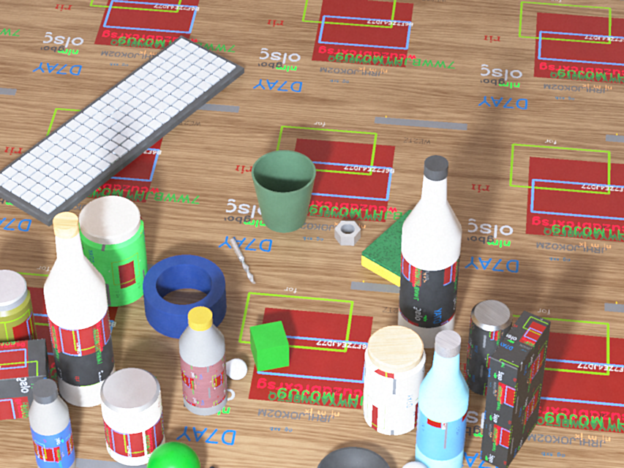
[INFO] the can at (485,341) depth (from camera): 7.5 feet
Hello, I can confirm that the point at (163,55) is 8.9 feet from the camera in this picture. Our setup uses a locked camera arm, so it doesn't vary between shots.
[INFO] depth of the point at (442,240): 7.2 feet
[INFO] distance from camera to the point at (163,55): 8.9 feet
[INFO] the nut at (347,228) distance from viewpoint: 8.1 feet
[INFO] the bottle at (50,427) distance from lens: 6.9 feet
